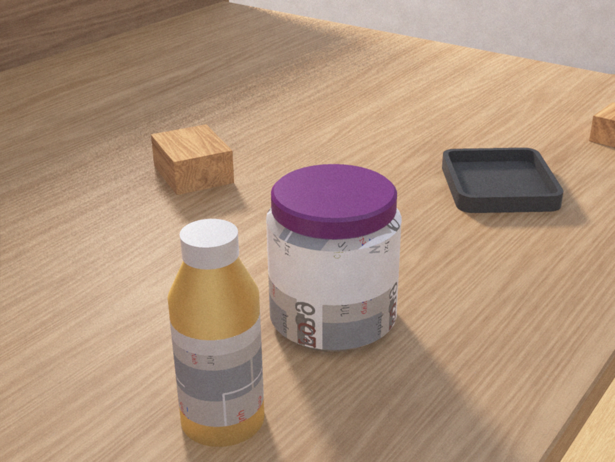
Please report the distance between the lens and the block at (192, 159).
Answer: The block at (192, 159) is at a depth of 743mm.
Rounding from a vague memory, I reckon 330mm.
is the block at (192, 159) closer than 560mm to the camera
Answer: no
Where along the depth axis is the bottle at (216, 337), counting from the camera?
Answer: The bottle at (216, 337) sits 441mm from the camera.
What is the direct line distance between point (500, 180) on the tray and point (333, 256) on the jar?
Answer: In the real scene, point (500, 180) on the tray and point (333, 256) on the jar are separated by 306mm, point to point.
